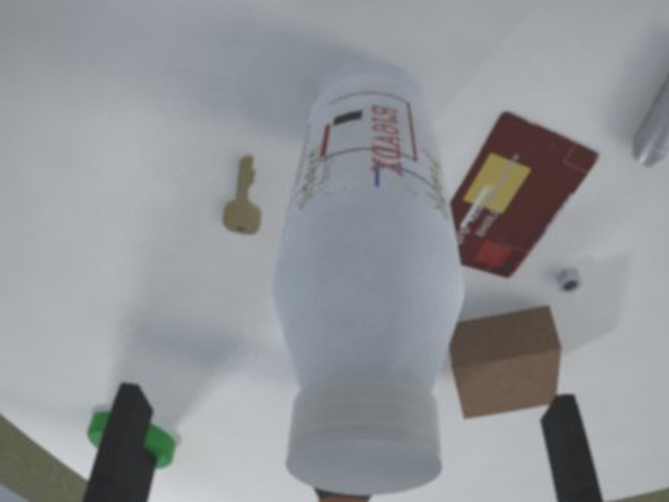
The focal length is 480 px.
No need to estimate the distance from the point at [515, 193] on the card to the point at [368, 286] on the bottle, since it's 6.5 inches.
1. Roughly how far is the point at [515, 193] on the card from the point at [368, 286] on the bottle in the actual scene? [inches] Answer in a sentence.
From the point at [515, 193] on the card to the point at [368, 286] on the bottle it is 6.5 inches.
